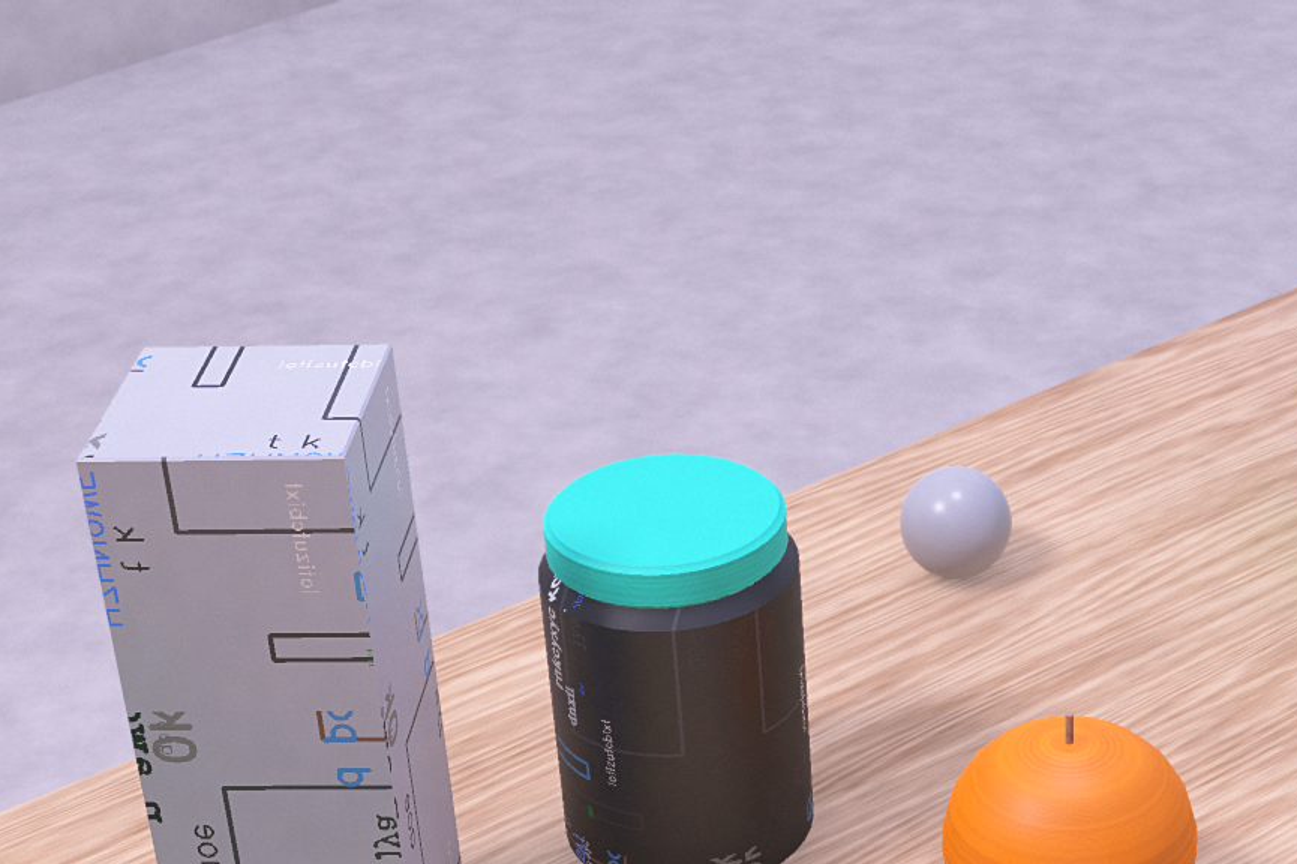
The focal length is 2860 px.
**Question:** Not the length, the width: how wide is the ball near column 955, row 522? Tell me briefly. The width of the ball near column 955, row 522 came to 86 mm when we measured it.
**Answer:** The answer is 86 mm.

